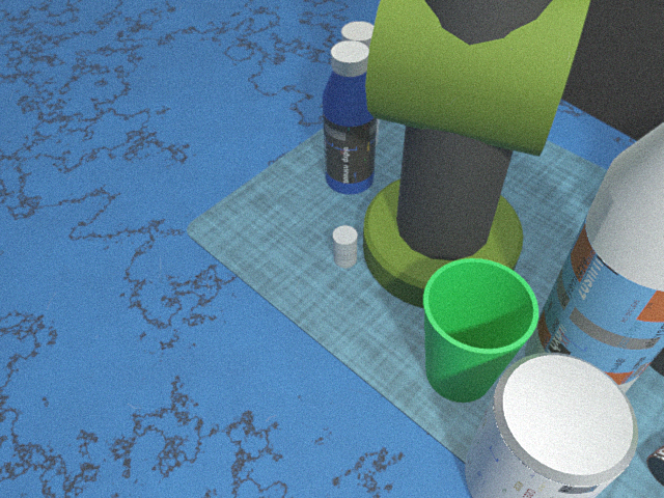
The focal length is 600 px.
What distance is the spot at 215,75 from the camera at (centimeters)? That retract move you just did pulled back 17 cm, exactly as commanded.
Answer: 69.4
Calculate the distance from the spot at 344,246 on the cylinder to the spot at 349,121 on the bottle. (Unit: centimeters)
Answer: 10.4
